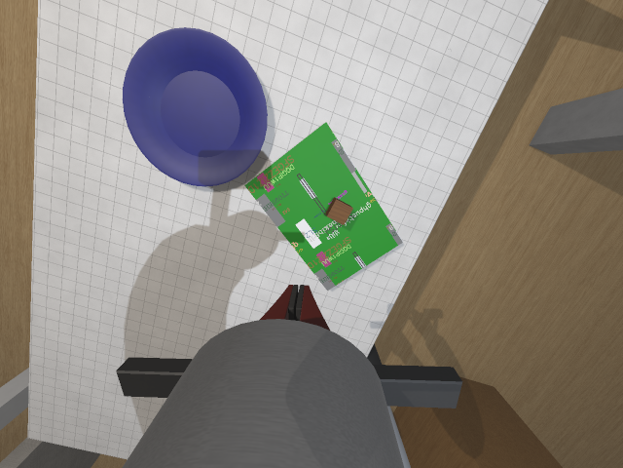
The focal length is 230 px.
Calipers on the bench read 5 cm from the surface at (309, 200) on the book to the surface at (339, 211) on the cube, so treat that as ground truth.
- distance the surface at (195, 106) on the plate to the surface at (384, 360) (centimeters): 157
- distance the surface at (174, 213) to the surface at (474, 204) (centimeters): 130
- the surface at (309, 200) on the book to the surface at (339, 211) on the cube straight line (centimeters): 5
